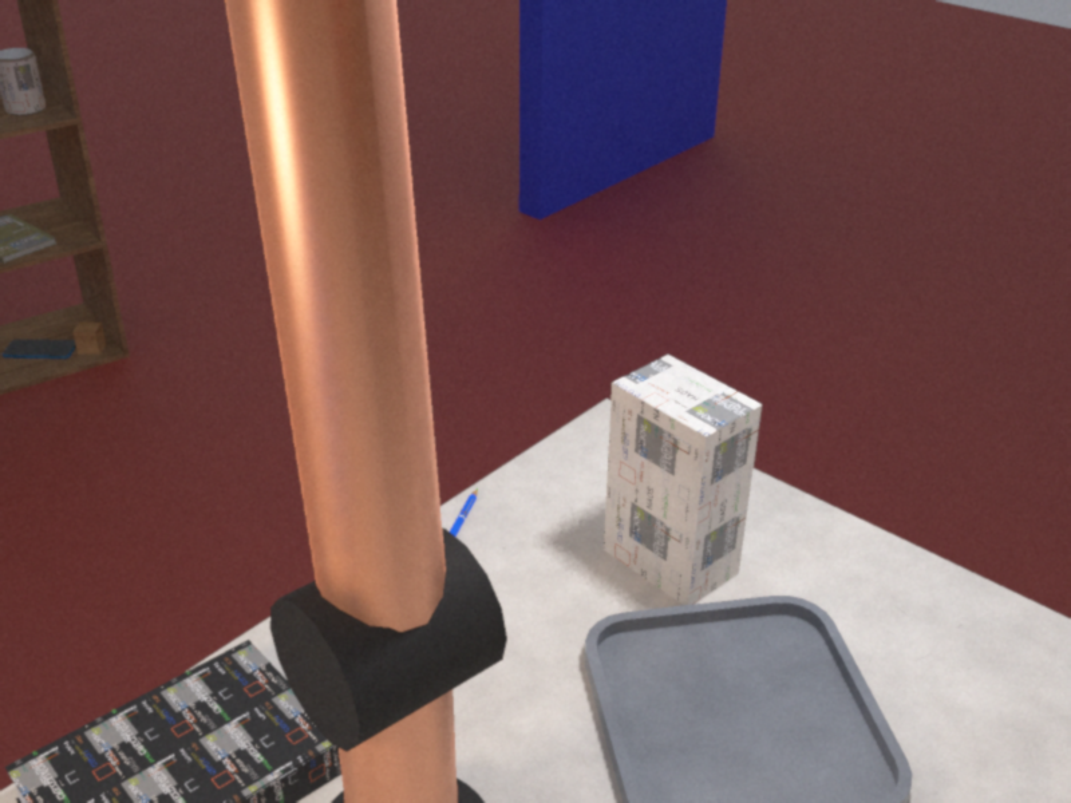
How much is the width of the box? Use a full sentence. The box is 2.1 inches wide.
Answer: The box has a width of 2.1 inches.
